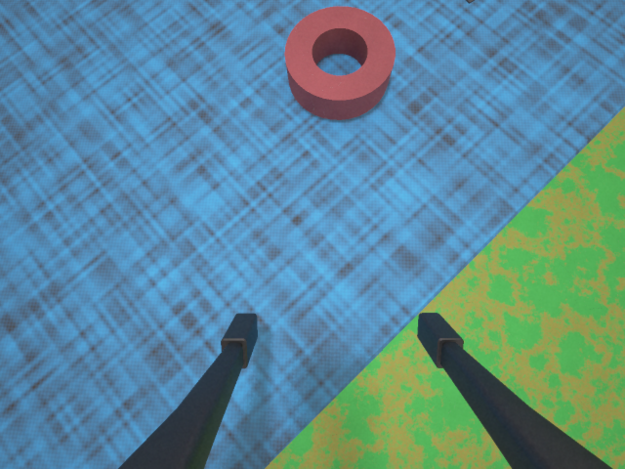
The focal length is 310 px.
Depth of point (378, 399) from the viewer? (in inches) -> The depth of point (378, 399) is 37.6 inches.
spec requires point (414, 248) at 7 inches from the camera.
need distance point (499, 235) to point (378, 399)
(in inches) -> Taking depth into account, point (499, 235) and point (378, 399) are 26.2 inches apart.
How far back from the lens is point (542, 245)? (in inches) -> Point (542, 245) is at a depth of 40.9 inches.
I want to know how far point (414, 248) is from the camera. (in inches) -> The depth of point (414, 248) is 6.8 inches.
